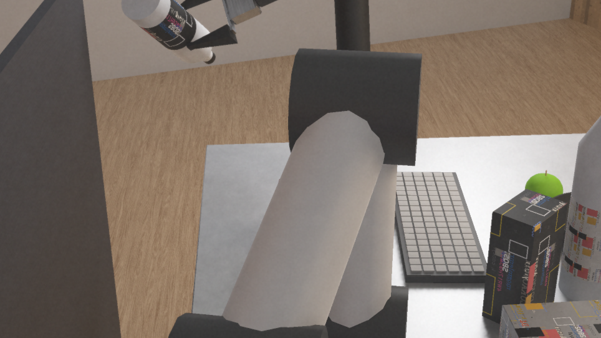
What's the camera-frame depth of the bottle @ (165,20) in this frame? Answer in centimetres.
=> 169.4 cm
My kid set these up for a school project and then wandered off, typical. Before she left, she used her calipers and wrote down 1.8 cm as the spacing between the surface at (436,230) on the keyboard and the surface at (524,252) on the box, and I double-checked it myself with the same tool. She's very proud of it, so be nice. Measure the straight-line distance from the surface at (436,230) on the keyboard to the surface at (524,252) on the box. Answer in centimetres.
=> About 28.9 cm, going by the photo. Is 1.8 cm a typo?
